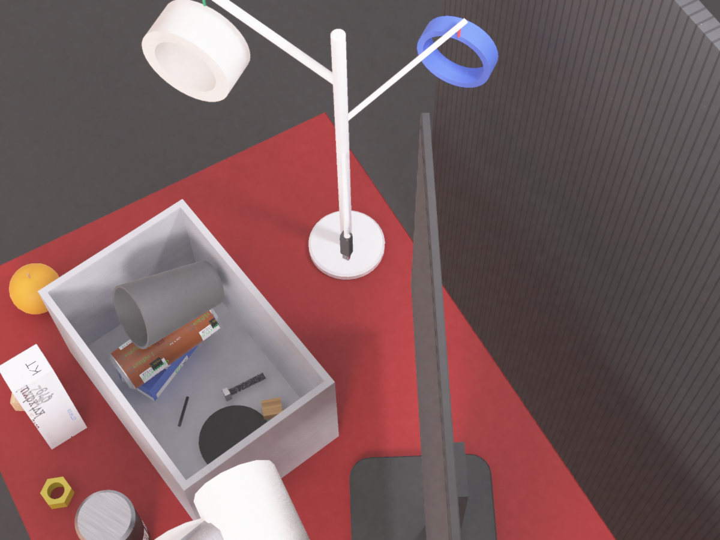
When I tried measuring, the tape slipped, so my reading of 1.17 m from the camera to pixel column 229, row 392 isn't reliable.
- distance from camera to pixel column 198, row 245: 1.48 m
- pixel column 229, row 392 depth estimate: 1.49 m
